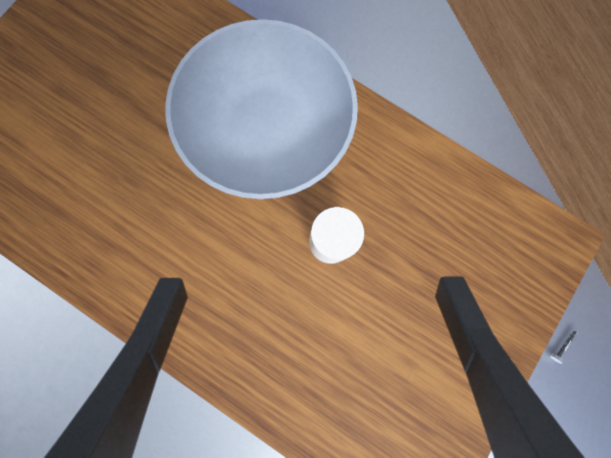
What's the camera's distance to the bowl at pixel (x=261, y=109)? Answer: around 25.2 centimetres
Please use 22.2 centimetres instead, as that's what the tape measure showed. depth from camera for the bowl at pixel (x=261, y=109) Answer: 22.2 centimetres
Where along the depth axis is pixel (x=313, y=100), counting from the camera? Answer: around 22 centimetres
